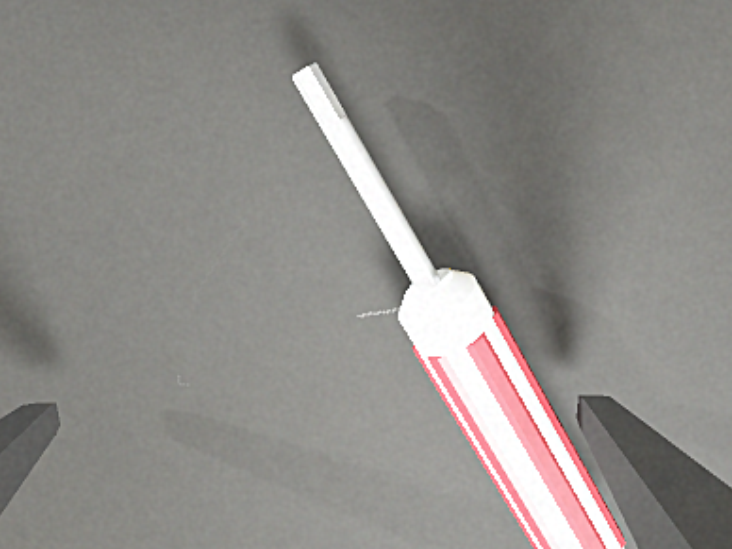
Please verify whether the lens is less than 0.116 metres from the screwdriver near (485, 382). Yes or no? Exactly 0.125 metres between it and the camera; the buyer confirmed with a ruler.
No
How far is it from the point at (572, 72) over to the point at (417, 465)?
0.105 metres
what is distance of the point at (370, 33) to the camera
0.117 metres
